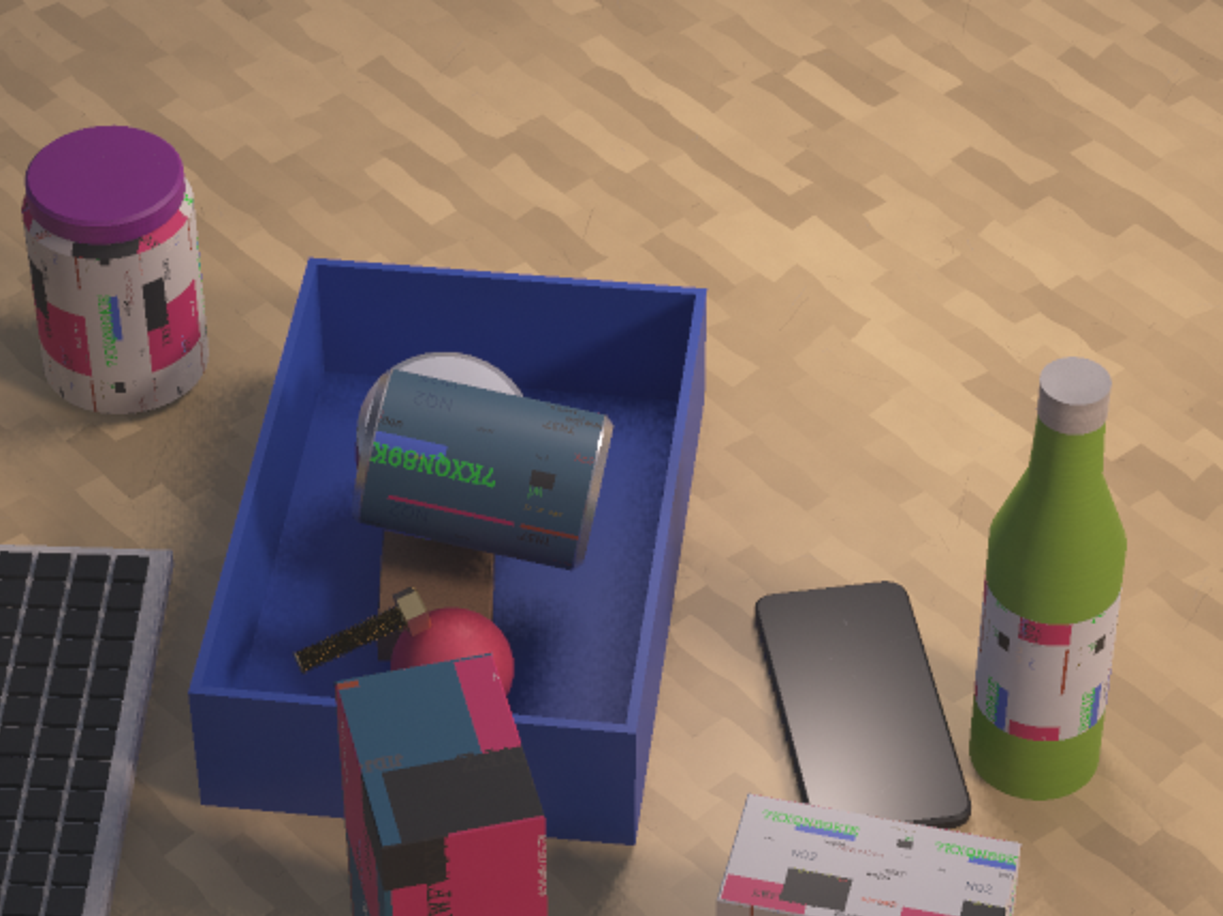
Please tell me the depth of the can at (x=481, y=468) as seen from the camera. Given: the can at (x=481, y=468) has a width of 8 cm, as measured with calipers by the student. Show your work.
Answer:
Actual size ≈ 8.0 cm (your figure)
Endpoints: (464, 545), (497, 390)
Size in the image = √((497 − 464)² + (545 − 390)²) = 158 px
Focal length ≈ 3810 px
Depth = focal length × actual size / size in the image = 3810 × 8.0 / 158 = 192.9 cm
